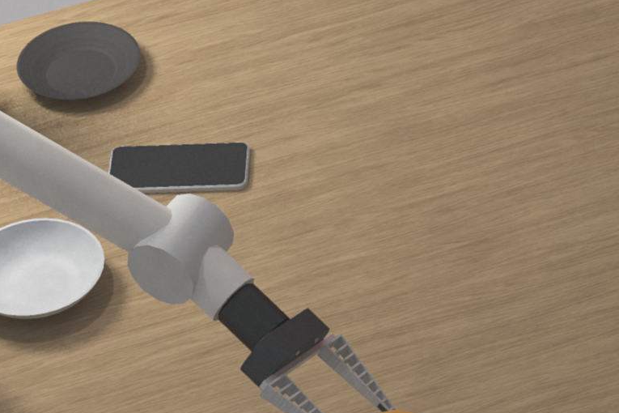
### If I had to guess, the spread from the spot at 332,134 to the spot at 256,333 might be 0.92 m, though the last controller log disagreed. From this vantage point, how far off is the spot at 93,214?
2.38 m.

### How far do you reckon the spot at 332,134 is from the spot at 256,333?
0.56 m.

